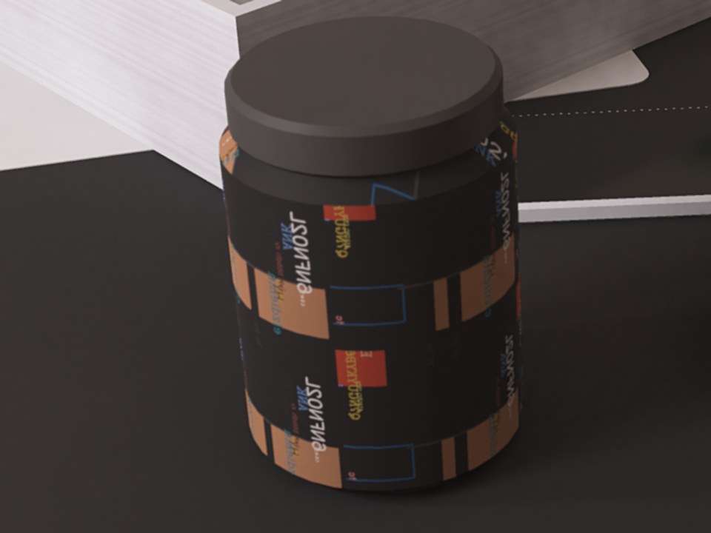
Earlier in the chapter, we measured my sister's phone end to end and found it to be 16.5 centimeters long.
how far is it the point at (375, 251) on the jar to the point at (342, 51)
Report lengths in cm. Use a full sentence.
As the crow flies, the point at (375, 251) on the jar to the point at (342, 51) is 6.2cm.

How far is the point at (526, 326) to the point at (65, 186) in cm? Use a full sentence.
The straight-line distance between the point at (526, 326) and the point at (65, 186) is 20.2cm.

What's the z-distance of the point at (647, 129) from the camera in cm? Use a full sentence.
The distance from the camera to the point at (647, 129) is 69.9cm.

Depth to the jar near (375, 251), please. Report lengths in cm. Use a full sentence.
Seen from the camera, the jar near (375, 251) lies at a depth of 48.3cm.

